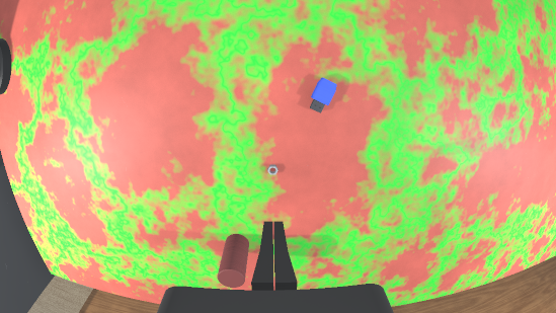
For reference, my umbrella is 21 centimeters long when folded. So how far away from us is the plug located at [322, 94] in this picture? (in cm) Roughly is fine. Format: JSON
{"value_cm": 23}

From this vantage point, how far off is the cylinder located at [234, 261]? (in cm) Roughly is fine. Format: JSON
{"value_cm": 25}

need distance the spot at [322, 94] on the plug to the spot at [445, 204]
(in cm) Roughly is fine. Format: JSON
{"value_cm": 23}

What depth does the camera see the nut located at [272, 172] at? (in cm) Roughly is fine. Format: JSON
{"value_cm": 27}

